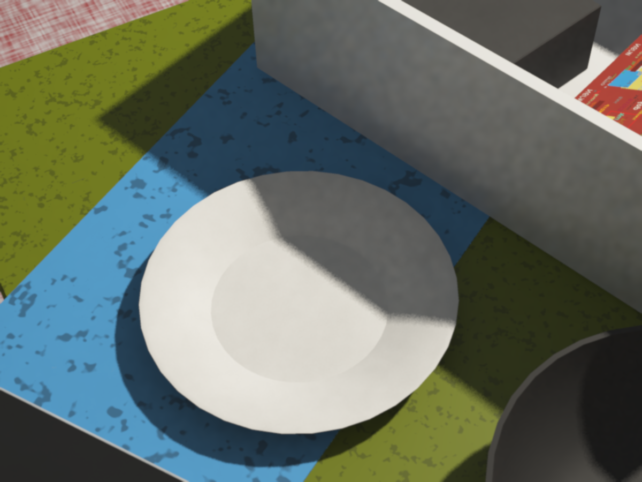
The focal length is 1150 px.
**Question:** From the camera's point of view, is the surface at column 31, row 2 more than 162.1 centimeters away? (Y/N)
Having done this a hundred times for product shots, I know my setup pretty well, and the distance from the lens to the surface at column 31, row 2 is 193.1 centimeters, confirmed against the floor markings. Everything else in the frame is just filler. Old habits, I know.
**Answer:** Y

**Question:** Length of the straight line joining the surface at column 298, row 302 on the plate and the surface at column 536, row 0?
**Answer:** Around 25.5 centimeters

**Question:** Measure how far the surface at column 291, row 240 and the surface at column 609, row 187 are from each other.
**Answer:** Around 19.3 centimeters

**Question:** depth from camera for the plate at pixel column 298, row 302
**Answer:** Around 67.3 centimeters

